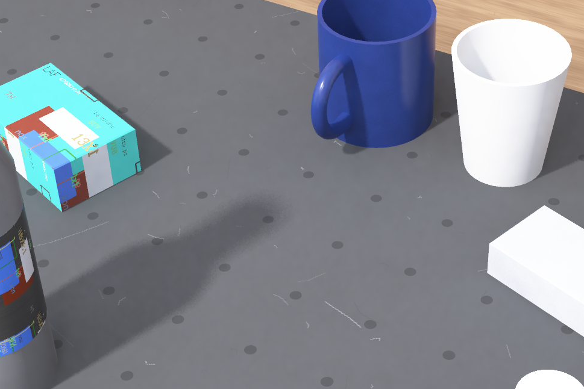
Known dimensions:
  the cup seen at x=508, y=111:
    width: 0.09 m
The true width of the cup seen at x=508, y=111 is 0.09 m.
